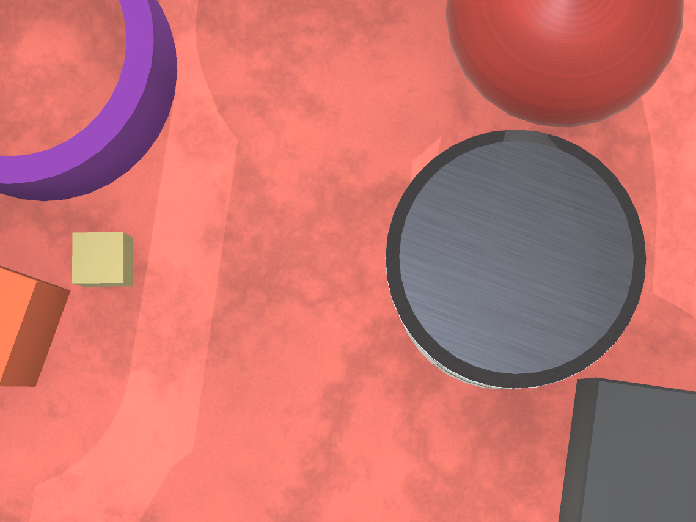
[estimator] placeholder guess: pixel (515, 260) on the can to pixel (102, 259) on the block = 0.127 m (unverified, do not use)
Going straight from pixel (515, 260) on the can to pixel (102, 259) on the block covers 0.166 m.
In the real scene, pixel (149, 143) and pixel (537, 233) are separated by 0.172 m, point to point.
